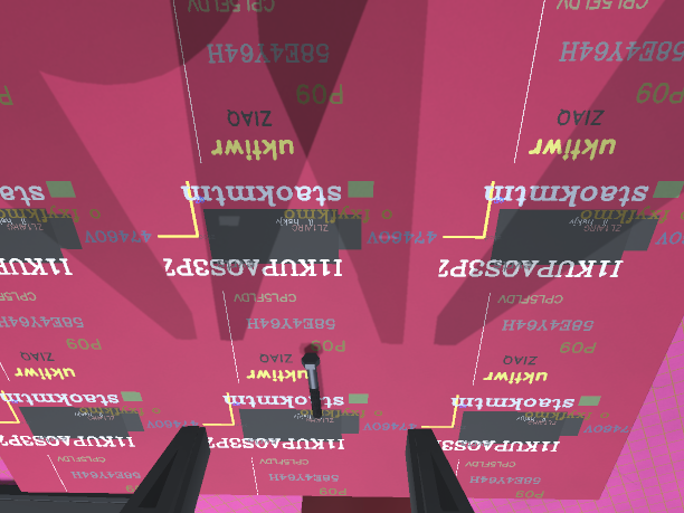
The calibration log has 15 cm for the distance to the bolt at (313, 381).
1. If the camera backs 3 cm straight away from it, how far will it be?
18 cm
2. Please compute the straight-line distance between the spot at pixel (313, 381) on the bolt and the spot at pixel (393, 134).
7.7 cm
